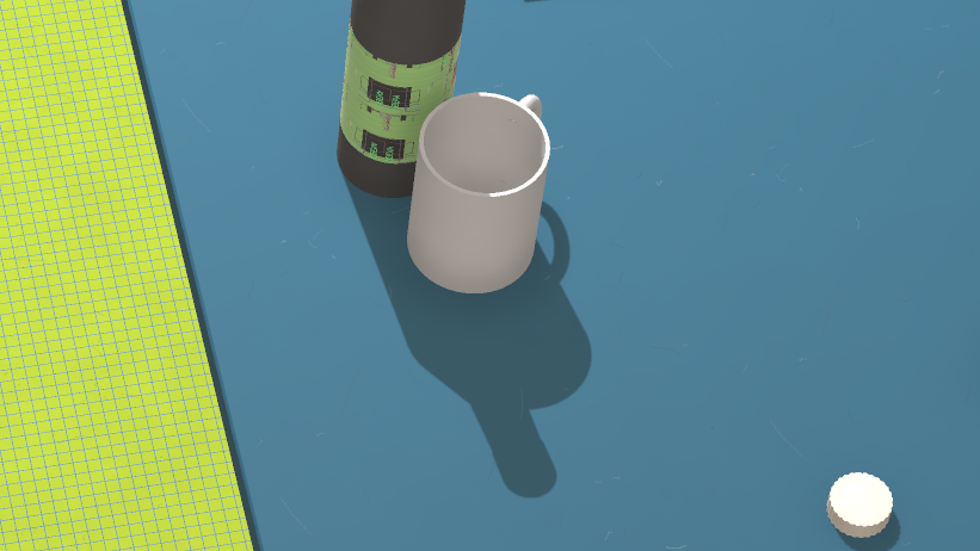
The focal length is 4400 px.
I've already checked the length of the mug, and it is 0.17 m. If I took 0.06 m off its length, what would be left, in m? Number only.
0.11
